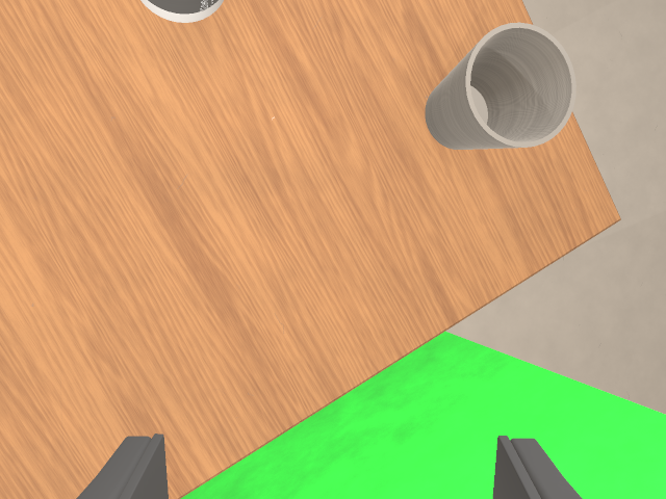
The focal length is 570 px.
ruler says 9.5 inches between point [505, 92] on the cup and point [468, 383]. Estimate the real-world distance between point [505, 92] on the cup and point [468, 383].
9.5 inches
